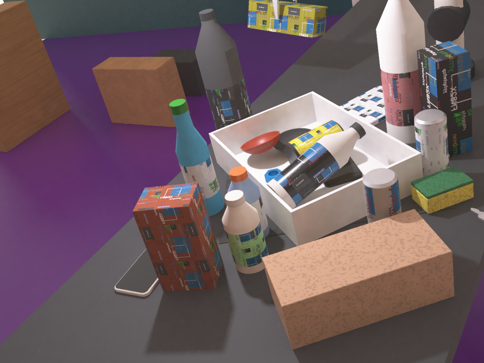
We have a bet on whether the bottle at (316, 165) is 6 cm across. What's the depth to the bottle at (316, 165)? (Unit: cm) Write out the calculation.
Real size ≈ 6.4 cm
Edge pixels: (308, 148), (331, 175)
Size in the image = sqrt((331 - 308)^2 + (175 - 148)^2) = 35 px
Focal length ≈ 600 px
Depth = focal length * real size / size in the image = 600 * 6.4 / 35 = 109.7 cm
